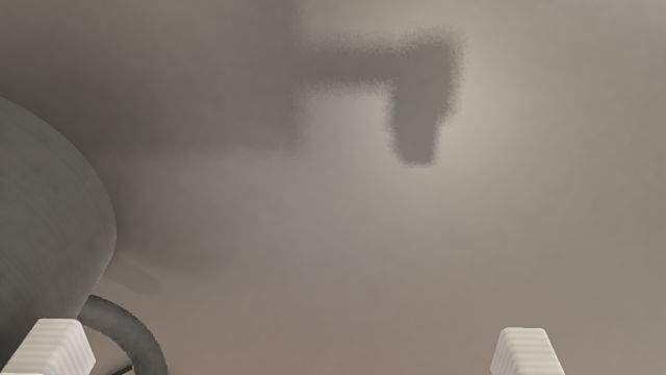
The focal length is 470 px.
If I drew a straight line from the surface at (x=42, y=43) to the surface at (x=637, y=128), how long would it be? 172 mm
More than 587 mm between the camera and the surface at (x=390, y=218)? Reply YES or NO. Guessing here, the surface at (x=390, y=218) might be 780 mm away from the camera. NO
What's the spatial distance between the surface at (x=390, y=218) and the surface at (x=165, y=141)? 76 mm
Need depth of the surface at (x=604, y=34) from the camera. 126 mm
